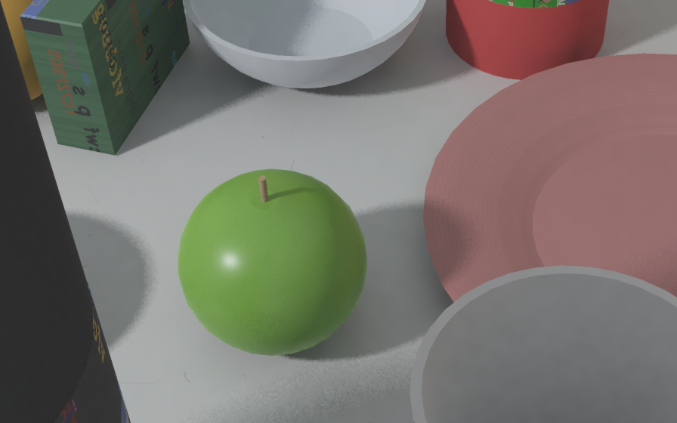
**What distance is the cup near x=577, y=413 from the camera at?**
Approximately 0.365 m.

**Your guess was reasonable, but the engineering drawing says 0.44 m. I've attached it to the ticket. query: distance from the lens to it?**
Using the given value, 0.44 m.

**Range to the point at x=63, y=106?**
The depth is 0.61 m.

